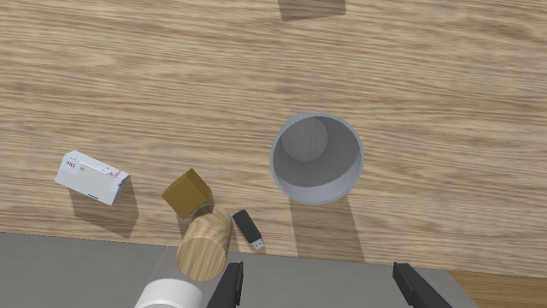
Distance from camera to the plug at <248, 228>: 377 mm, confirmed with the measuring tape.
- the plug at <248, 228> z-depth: 377 mm
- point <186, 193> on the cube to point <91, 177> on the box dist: 93 mm
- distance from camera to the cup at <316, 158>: 362 mm
